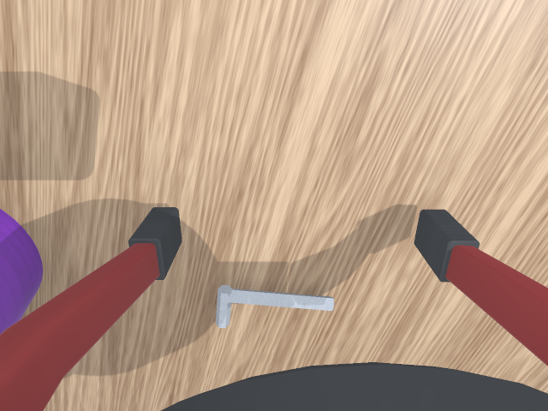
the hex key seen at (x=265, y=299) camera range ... 16 cm
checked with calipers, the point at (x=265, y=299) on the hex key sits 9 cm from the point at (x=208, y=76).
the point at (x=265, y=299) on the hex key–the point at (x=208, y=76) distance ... 9 cm
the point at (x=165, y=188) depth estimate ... 13 cm
